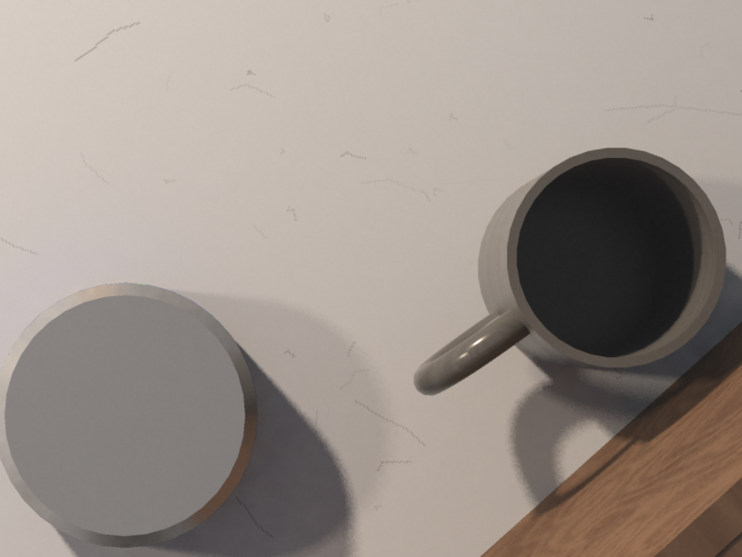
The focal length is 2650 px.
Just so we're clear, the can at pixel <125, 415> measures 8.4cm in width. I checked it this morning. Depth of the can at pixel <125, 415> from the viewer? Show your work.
Real span ≈ 8.4 cm, as given
Edge pixels: (32, 508), (218, 322)
Span in the image = √((218 - 32)² + (508 - 322)²) = 263 px
Depth = focal length × real span / span in the image = 2650 × 8.4 / 263 = 84.6 cm
